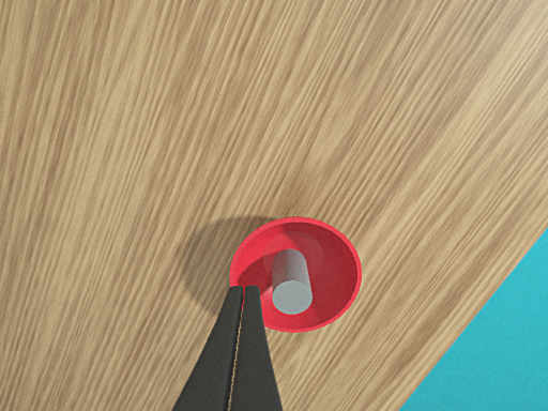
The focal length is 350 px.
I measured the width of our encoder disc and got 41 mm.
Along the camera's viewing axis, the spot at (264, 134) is 235 mm out.
